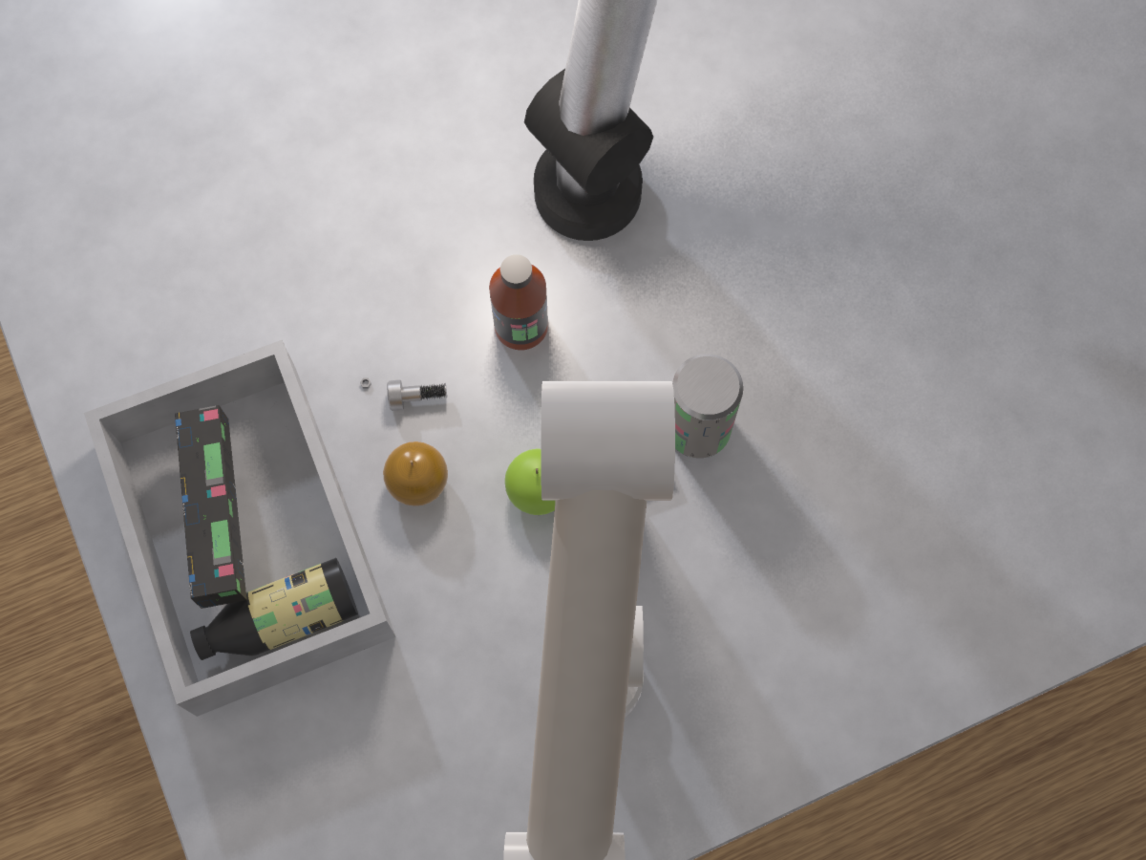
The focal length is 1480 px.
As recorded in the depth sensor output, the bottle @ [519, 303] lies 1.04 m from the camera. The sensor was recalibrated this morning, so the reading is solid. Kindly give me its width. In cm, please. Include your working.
Depth ≈ 104.0 cm, as given
Endpoints: (490, 305), (546, 299)
Span in the image = √((546 - 490)² + (305 - 299)²) = 56 px
Physical span = depth · span in the image / focal length = 104.0 · 56 / 1480 = 3.9 cm
